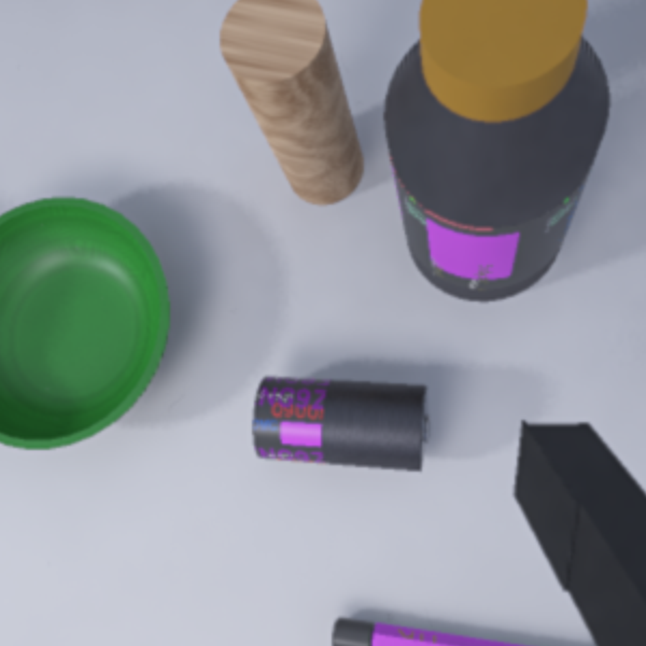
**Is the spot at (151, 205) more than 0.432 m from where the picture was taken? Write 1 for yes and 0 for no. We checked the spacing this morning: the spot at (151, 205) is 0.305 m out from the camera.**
0

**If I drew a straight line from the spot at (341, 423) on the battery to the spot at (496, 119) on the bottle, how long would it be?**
0.109 m

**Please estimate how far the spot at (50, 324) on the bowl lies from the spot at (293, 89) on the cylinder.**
0.141 m

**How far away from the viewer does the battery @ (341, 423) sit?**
0.244 m

